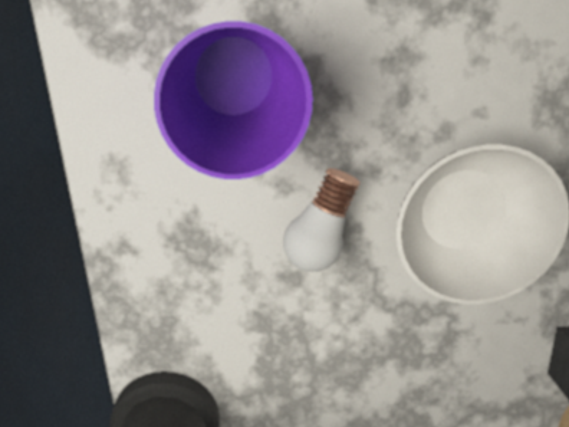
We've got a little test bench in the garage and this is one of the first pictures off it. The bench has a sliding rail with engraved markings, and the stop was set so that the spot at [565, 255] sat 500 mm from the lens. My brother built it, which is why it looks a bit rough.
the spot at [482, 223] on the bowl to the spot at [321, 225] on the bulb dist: 128 mm
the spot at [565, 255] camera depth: 500 mm
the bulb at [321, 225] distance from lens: 438 mm
